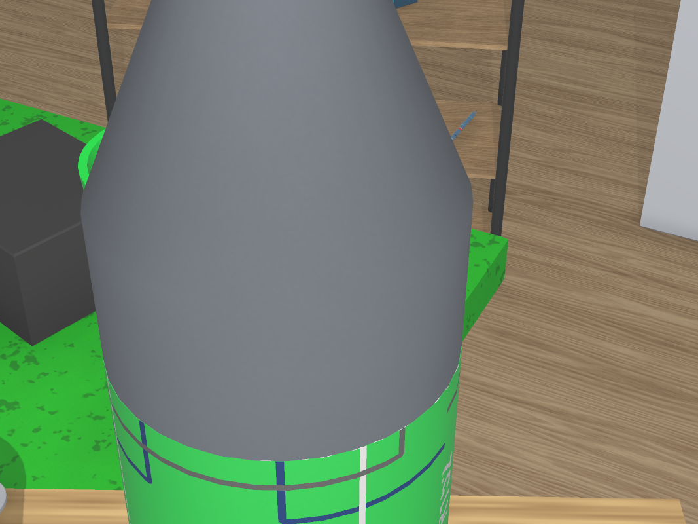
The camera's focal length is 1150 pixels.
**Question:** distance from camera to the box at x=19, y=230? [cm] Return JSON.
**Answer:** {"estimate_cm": 46.5}

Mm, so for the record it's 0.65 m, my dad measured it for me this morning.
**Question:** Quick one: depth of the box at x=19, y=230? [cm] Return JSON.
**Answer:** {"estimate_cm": 65}

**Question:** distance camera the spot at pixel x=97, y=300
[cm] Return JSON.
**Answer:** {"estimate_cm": 30.7}

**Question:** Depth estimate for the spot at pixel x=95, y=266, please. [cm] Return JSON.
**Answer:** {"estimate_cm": 29.6}

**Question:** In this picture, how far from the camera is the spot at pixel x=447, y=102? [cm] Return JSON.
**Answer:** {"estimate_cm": 267.9}

